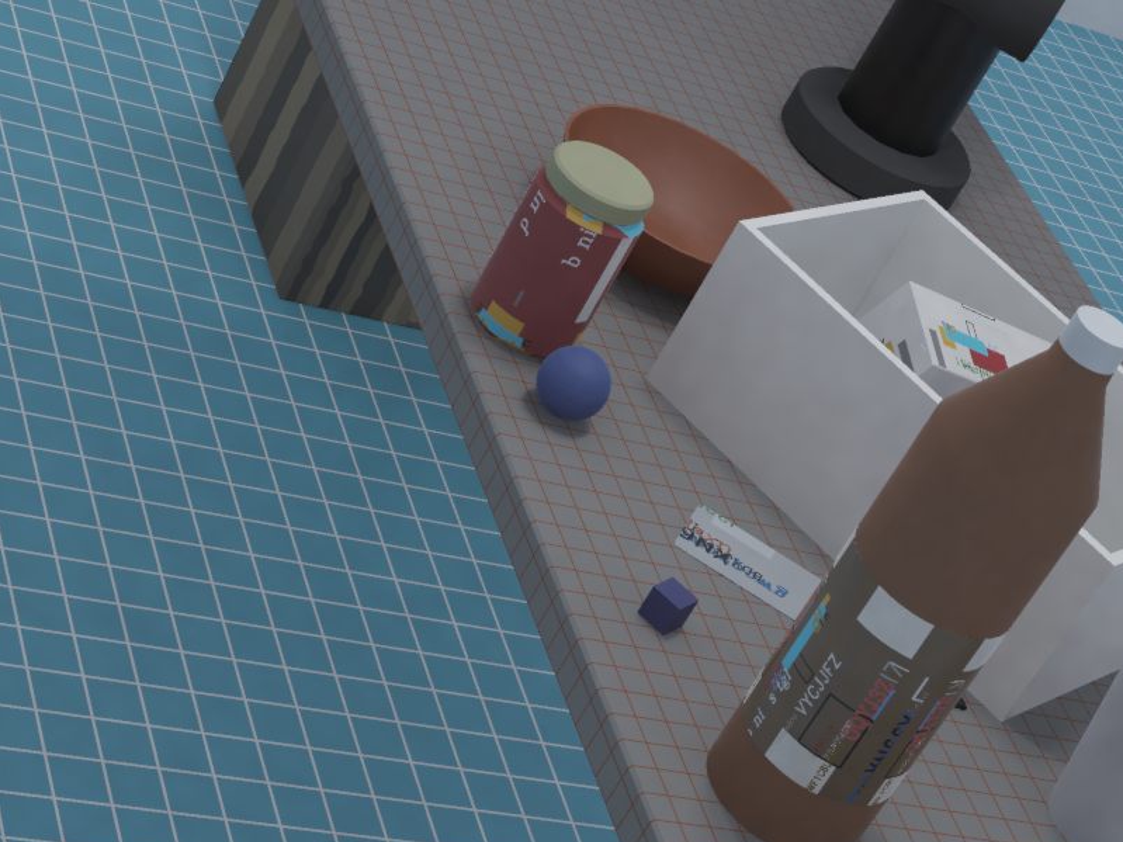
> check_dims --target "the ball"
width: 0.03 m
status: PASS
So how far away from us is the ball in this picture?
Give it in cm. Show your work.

Real size = 3.0 cm (your figure)
Endpoints: (547, 409), (600, 357)
Apparent size = √((600 - 547)² + (409 - 357)²) = 74 px
Focal length ≈ 2990 px
Depth = focal length × real size / apparent size = 2990 × 3.0 / 74 = 121.2 cm
